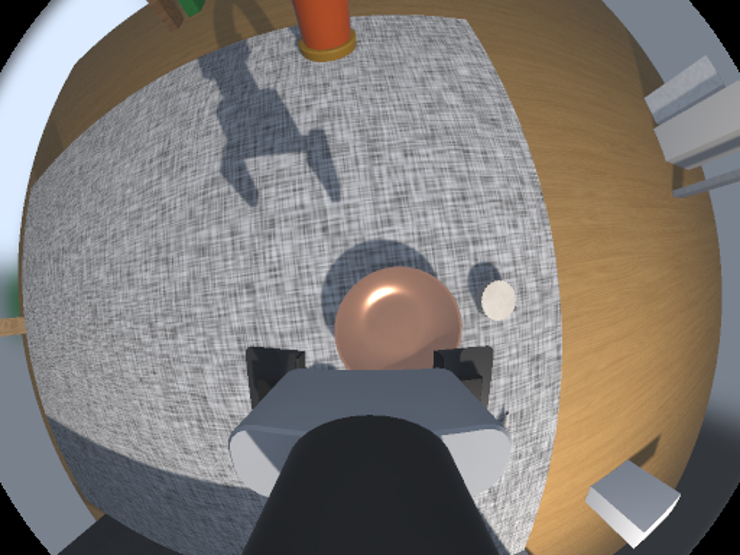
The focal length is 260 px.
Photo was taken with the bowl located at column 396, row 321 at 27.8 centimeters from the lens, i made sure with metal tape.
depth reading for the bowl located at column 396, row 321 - 27.8 centimeters.
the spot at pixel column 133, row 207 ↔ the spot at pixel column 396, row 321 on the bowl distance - 42.9 centimeters.
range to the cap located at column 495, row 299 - 26.5 centimeters.
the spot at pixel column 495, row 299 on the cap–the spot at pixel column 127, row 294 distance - 50.6 centimeters.
